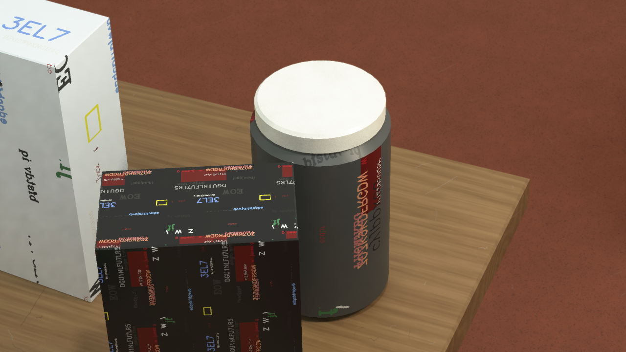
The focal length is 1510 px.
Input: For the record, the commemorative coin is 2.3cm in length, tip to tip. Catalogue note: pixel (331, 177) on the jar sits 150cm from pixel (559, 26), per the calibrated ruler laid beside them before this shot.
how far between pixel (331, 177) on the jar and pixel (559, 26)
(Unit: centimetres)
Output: 150 cm.
